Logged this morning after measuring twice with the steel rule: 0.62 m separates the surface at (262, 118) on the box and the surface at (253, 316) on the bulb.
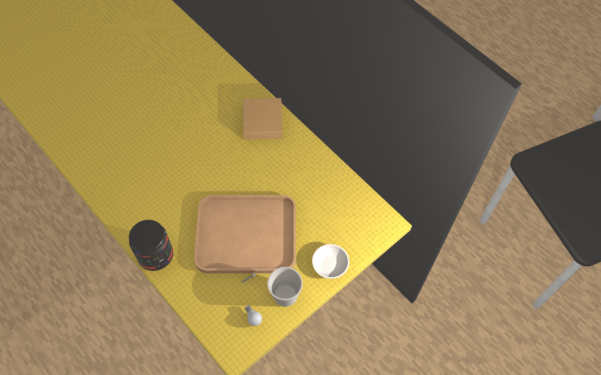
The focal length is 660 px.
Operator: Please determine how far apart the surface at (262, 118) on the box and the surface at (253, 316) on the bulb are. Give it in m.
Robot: 0.62 m
